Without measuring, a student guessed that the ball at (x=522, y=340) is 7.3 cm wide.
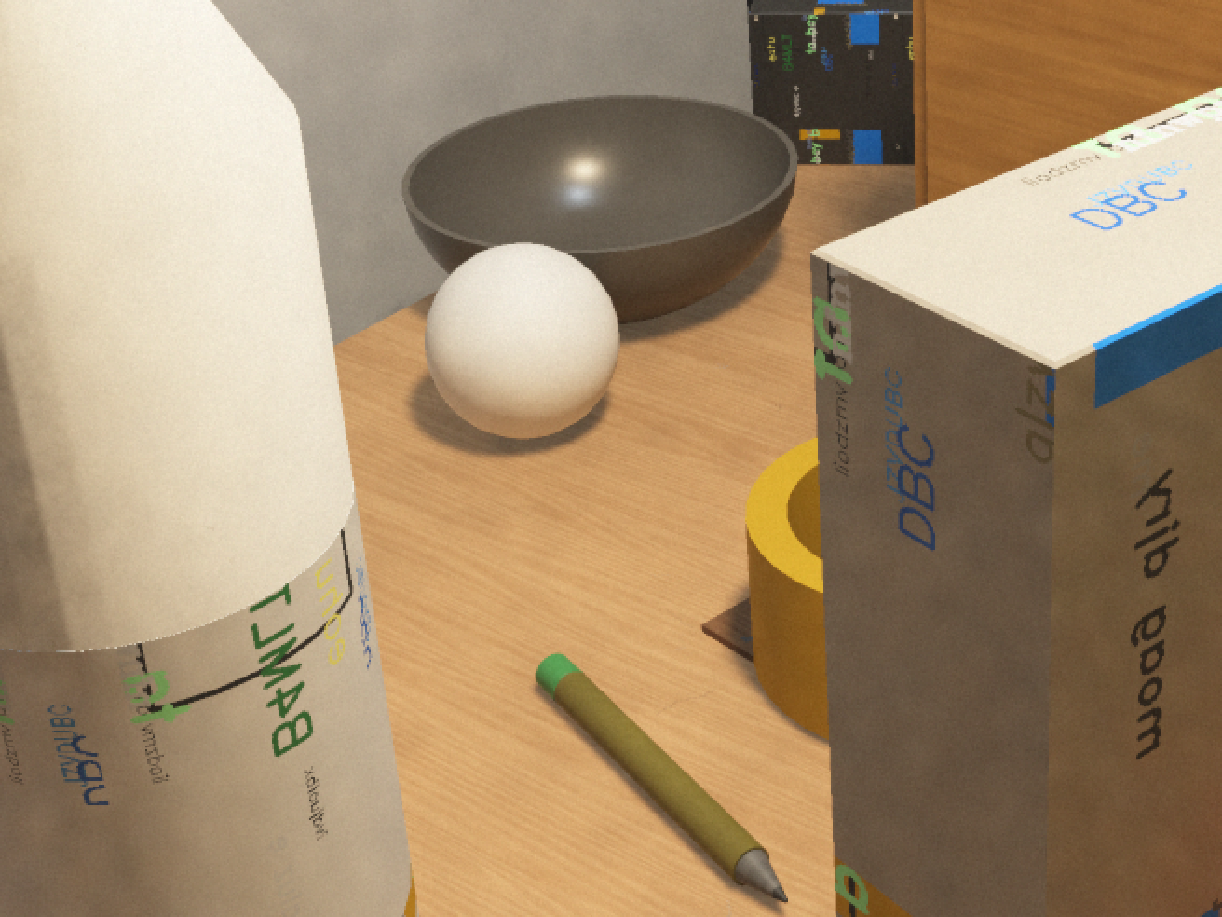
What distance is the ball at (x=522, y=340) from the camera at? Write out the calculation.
Real size ≈ 6.5 cm
Edge pixels: (425, 341), (619, 341)
Size in pixels = 619 − 425 = 194 px
Focal length ≈ 2170 px
Depth = focal length × real size ÷ size in pixels = 2170 × 6.5 ÷ 194 = 72.7 cm
